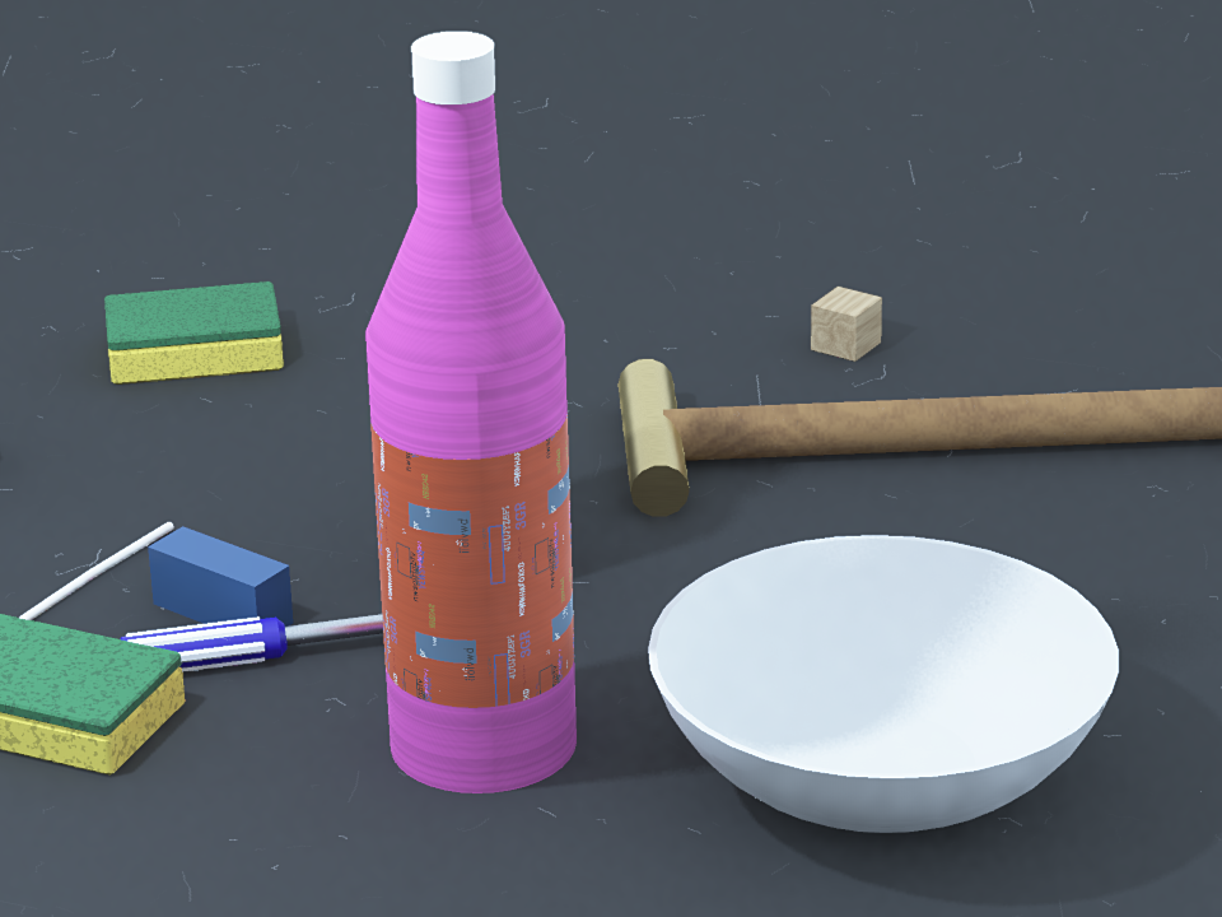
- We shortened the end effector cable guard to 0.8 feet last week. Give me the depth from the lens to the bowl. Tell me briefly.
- Roughly 4.5 feet.
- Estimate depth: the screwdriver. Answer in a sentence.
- It's about 4.6 feet away.
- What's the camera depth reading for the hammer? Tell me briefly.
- Approximately 5.1 feet.
